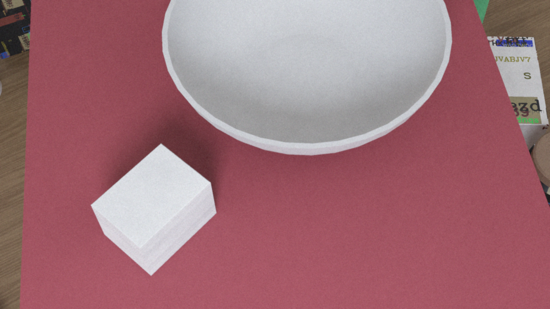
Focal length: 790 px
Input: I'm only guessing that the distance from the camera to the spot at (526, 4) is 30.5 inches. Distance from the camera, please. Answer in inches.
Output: Somewhere near 41 inches.
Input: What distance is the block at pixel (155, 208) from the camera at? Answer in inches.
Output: The block at pixel (155, 208) sits about 15.5 inches away.
